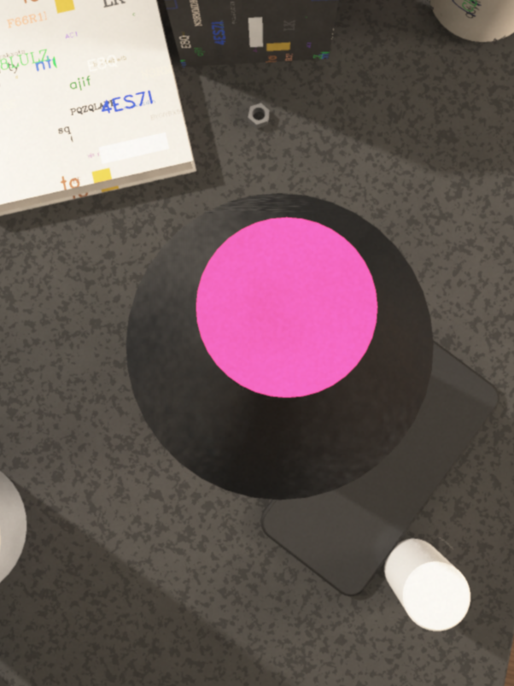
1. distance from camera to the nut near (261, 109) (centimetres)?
About 42.7 centimeters from the camera.
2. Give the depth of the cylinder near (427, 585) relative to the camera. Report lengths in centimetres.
It's roughly 34.8 centimeters from the lens.
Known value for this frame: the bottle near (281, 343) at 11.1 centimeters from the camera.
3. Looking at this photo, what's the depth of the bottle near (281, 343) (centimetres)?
That's 11.1 centimeters.
